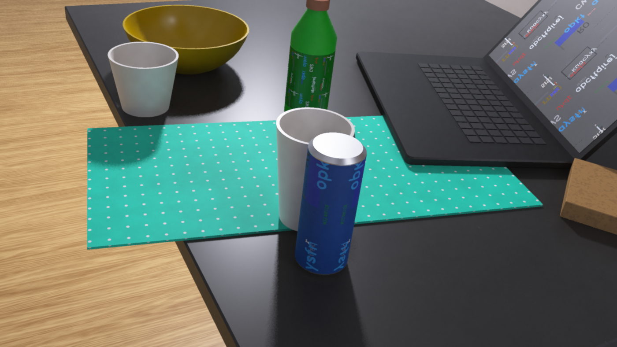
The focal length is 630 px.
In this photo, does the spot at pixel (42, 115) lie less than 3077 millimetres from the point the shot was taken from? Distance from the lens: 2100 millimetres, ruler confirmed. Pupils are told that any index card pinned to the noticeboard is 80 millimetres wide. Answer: yes
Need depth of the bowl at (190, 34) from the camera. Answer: It's 914 millimetres away.
